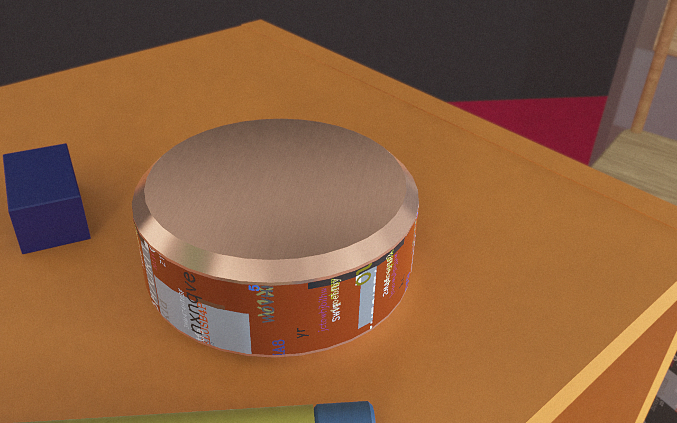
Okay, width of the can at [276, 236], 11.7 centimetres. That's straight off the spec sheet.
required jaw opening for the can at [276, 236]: 11.7 centimetres
